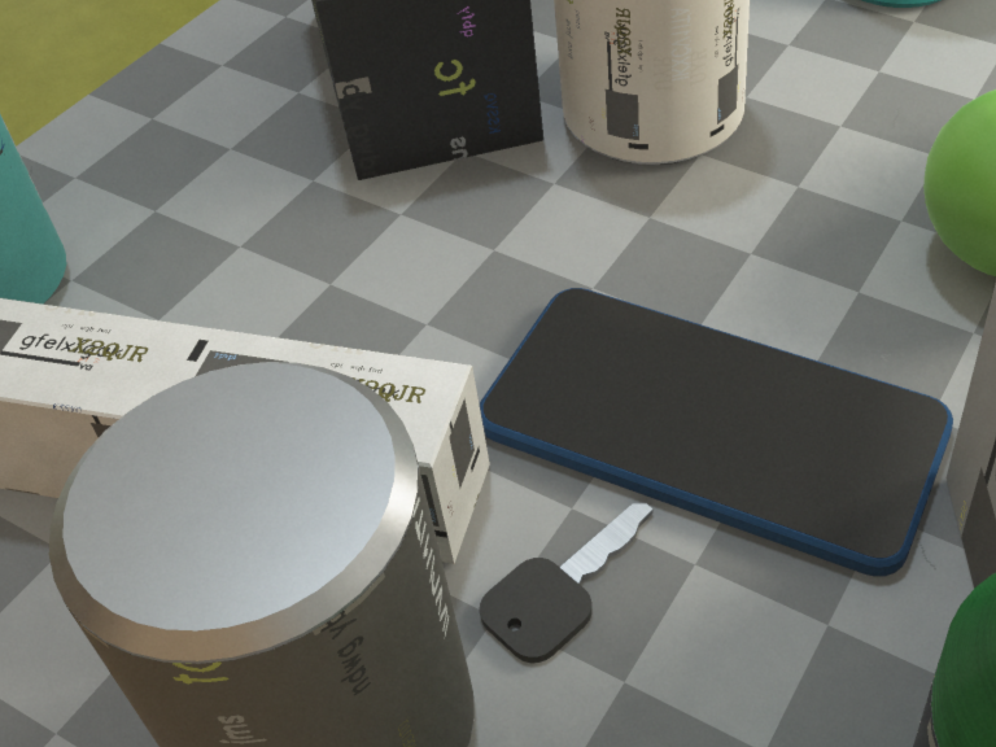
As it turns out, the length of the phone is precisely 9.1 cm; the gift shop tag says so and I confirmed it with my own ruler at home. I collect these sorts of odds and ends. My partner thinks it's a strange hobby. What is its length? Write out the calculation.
Physical size ≈ 9.1 cm (given)
No estimate is needed, so the answer is 9.1 cm.
